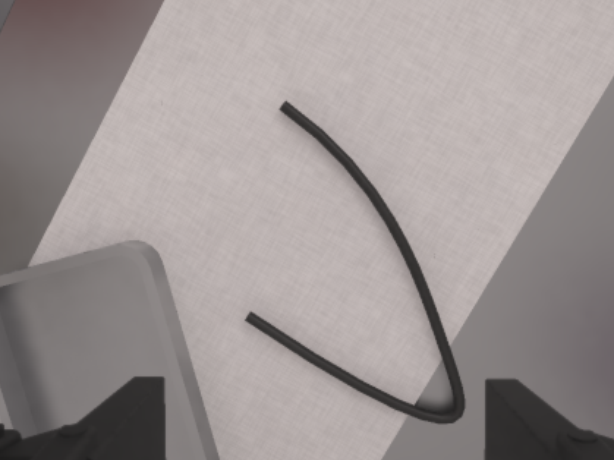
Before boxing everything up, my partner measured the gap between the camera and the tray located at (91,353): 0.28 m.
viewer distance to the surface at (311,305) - 0.28 m
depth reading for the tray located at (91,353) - 0.28 m
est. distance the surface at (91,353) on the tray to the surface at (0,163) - 0.11 m
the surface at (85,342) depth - 0.28 m
